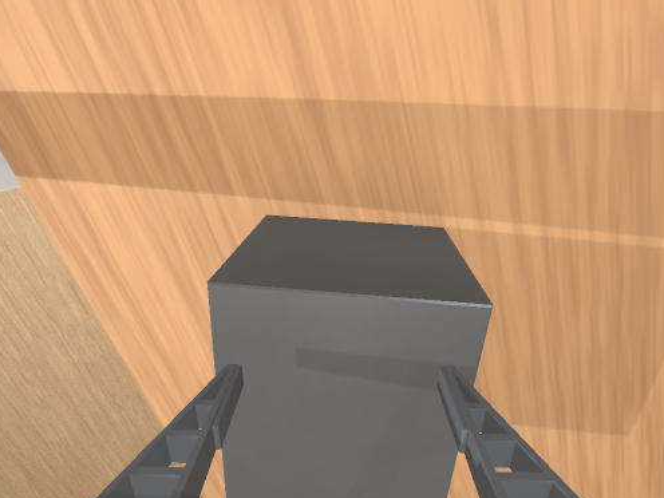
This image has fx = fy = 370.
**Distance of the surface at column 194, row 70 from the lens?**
approx. 18.8 cm

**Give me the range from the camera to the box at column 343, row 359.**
approx. 14 cm

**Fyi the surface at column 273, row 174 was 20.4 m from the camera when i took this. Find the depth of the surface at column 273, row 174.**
It looks closer to 20.4 cm, so I'd double-check that 20.4 m.

